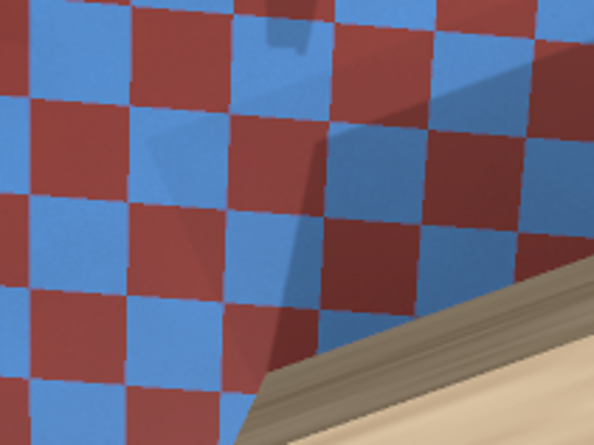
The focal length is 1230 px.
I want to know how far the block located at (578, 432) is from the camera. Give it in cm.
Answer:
16 centimetres
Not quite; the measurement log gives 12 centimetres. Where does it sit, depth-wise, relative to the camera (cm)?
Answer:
12 centimetres
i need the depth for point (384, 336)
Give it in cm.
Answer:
14 centimetres
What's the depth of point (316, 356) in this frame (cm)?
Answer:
15 centimetres
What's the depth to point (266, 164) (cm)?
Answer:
14 centimetres
